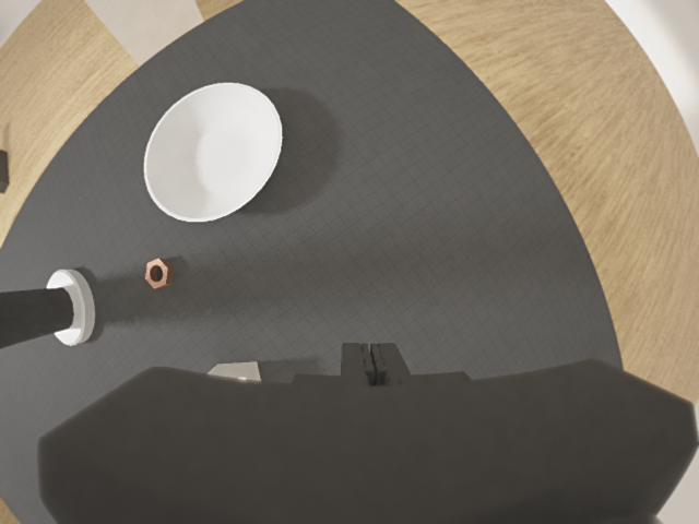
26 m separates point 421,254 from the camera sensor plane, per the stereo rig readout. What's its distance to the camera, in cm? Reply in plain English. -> That 26 m doesn't fit this picture. I'd estimate 26 centimetres.
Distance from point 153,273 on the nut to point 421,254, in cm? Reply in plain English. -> They're about 26.1 centimetres apart.
